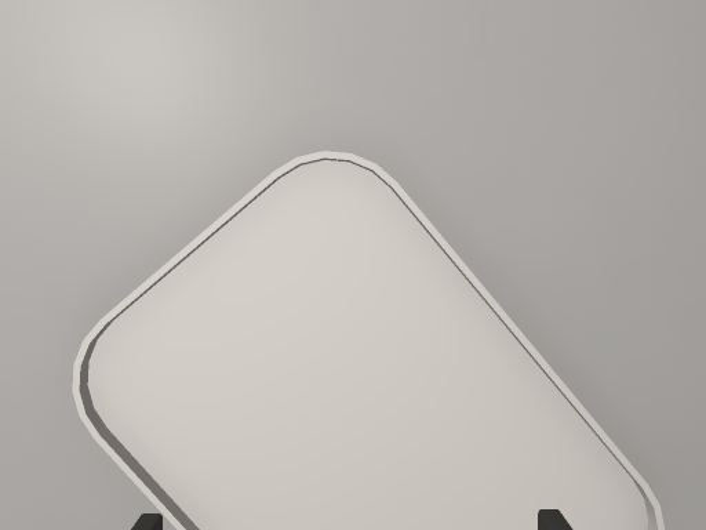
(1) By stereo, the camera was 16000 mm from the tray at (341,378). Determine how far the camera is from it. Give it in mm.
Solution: That 16000 mm doesn't fit this picture. I'd estimate 224 mm.
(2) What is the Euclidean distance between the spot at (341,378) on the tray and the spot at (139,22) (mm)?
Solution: Around 146 mm, point to point.
